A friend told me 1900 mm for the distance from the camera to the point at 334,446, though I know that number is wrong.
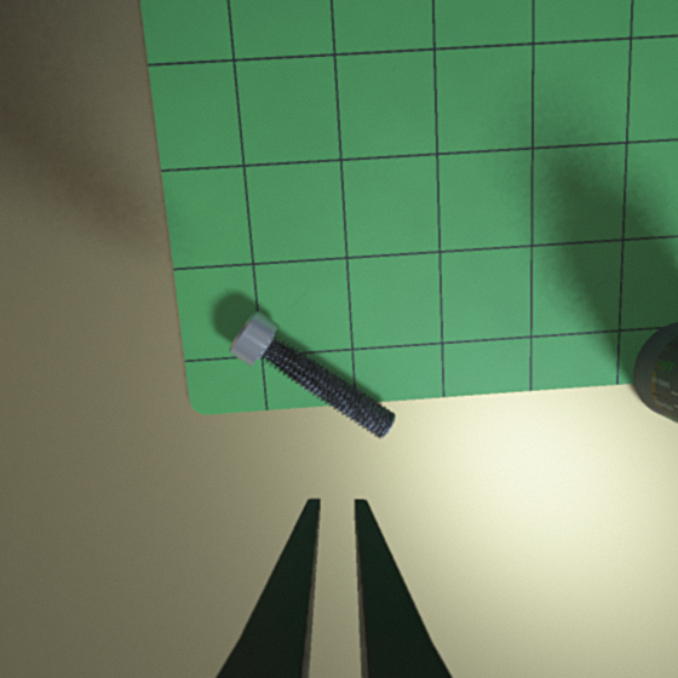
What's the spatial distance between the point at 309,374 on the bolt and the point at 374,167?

Around 106 mm, point to point.

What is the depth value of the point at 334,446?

Roughly 266 mm from the viewpoint.

